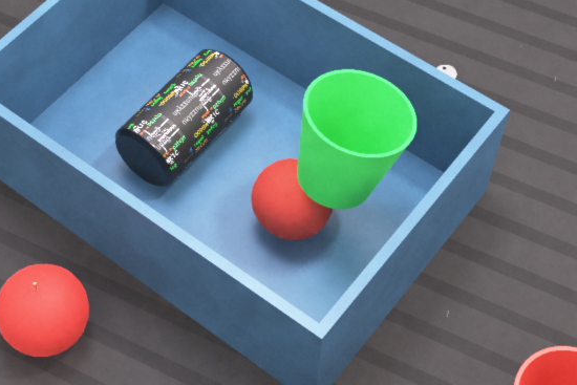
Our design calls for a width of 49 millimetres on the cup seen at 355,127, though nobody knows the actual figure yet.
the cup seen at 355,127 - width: 84 millimetres
